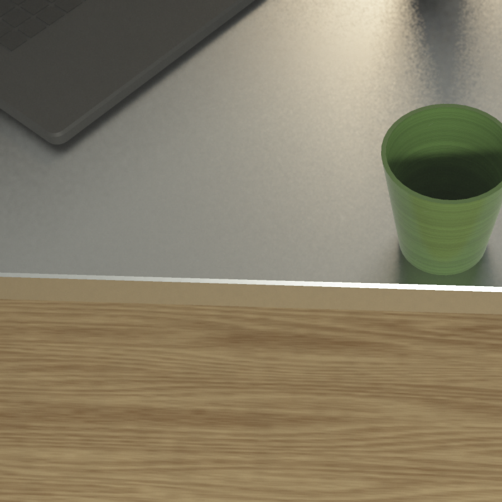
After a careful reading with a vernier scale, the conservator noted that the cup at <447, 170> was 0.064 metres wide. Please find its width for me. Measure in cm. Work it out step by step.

True size ~ 6.4 cm (your figure)
No estimate is needed, so the answer is 6.4 cm.
